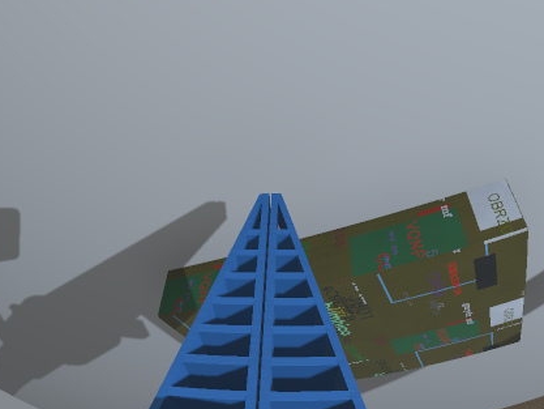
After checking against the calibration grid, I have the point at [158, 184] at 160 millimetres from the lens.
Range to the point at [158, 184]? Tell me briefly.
160 millimetres, going by the figure you gave.
